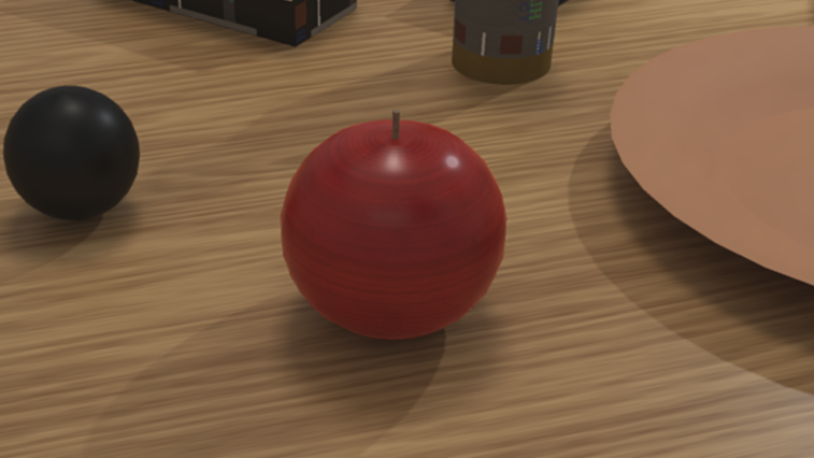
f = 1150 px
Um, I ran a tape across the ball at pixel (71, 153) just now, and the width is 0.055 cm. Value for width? That 0.055 cm doesn't fit this picture. I'd estimate 0.055 m.
